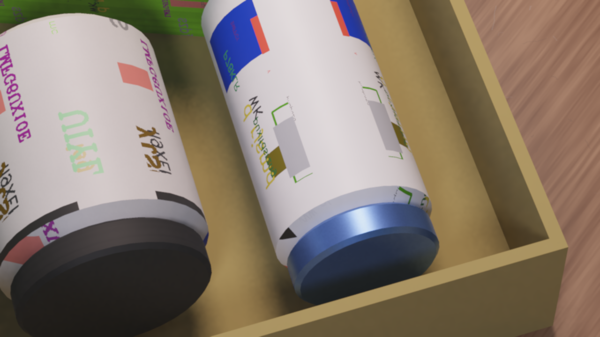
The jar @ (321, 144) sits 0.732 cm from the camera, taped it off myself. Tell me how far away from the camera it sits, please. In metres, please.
Roughly 0.732 metres. The 0.732 cm figure must have the wrong number or unit.
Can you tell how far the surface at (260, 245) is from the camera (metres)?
0.788 metres, roughly.
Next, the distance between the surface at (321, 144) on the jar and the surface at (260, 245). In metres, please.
That's roughly 0.076 metres.
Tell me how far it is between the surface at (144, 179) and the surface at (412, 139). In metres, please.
It's about 0.152 metres.
